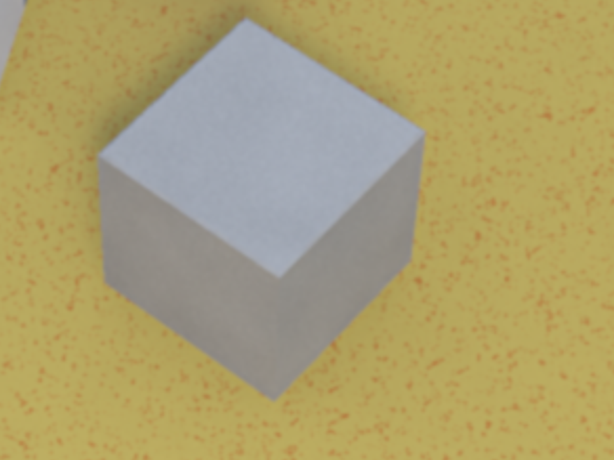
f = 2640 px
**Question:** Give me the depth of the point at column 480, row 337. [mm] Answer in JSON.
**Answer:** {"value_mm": 476}

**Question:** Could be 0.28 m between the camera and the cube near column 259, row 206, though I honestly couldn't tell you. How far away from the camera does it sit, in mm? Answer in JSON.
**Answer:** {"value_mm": 442}

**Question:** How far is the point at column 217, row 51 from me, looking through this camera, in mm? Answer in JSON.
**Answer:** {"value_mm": 461}

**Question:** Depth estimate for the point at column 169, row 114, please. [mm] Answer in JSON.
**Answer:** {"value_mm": 453}

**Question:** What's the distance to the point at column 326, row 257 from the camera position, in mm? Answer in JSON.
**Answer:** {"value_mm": 448}

